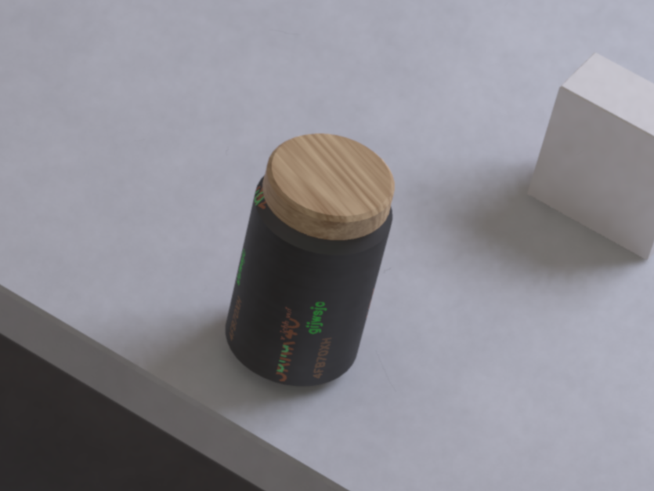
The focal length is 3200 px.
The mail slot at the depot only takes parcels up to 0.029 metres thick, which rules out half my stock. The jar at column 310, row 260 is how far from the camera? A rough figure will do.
The jar at column 310, row 260 sits about 1.4 metres away.
